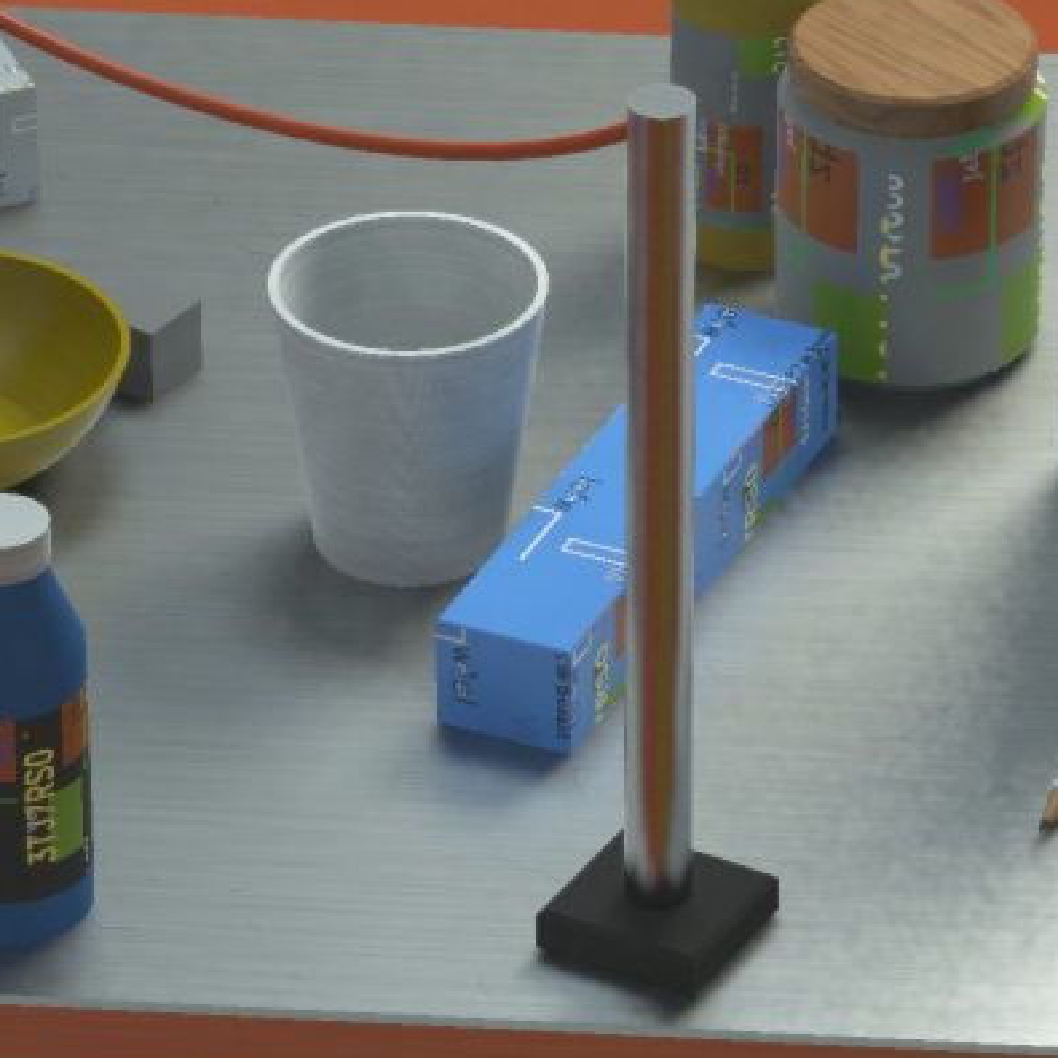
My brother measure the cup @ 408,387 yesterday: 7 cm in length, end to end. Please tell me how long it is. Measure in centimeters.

7 cm

